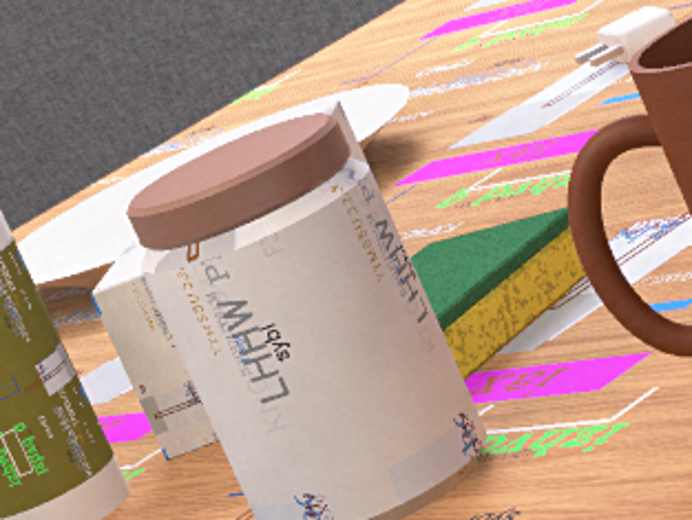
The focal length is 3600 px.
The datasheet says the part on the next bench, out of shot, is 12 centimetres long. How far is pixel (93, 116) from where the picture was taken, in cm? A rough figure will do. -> 521 centimetres
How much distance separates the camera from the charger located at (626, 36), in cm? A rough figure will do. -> 168 centimetres
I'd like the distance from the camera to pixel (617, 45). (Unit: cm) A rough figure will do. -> 169 centimetres
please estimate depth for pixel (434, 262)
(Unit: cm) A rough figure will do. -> 134 centimetres
